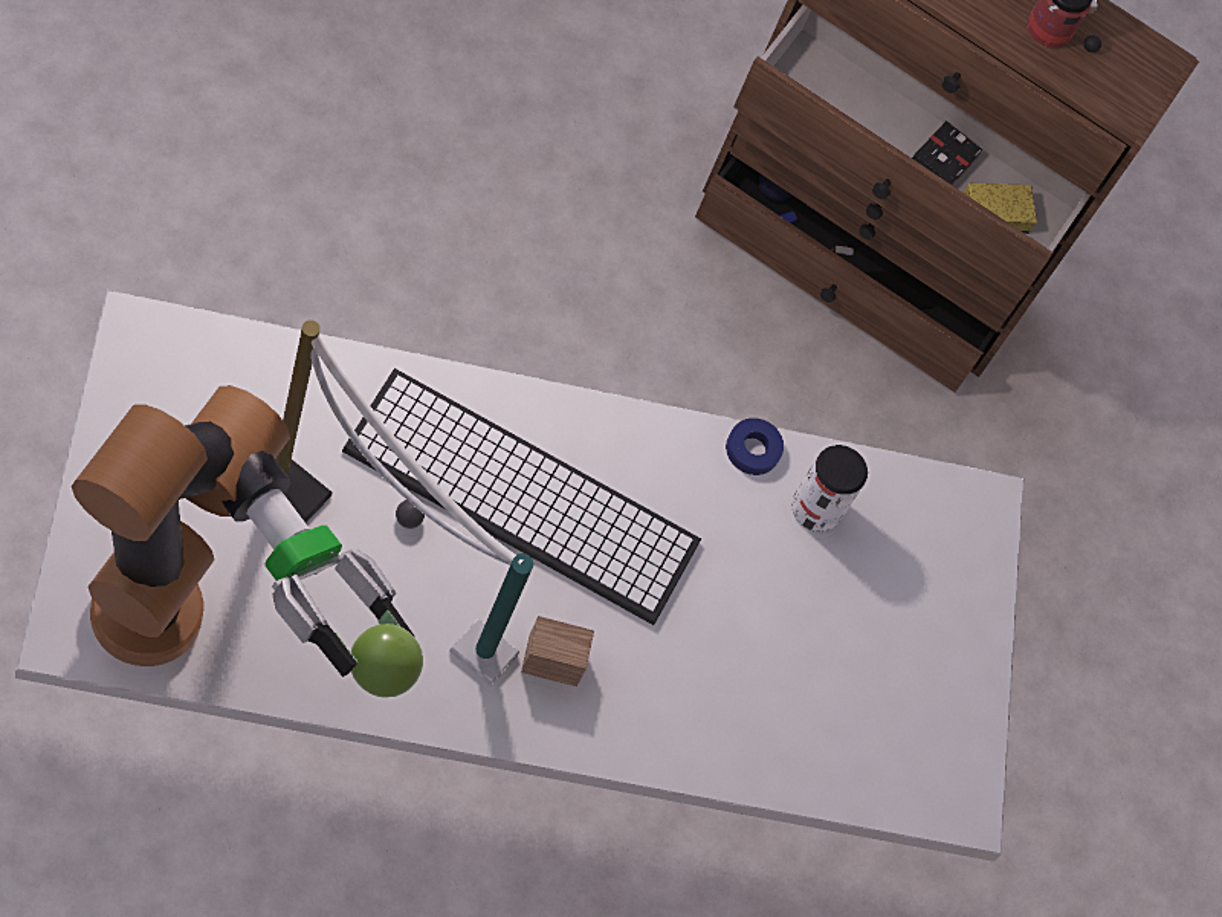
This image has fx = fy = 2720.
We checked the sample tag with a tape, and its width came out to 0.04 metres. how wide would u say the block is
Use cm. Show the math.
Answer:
Distance from the camera ~ 319.1 cm
Opposite edges: (527, 643), (588, 659)
Size in pixels = sqrt((588 - 527)**2 + (659 - 643)**2) = 63 px
Actual size = distance from the camera * size in pixels / focal length = 319.1 * 63 / 2720 = 7.4 cm
